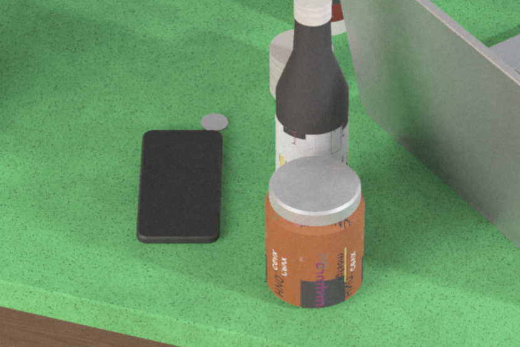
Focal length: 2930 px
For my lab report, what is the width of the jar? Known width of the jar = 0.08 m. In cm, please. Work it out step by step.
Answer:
Real size ≈ 8.0 cm (given)
There's nothing to calculate: the width is 8.0 cm.
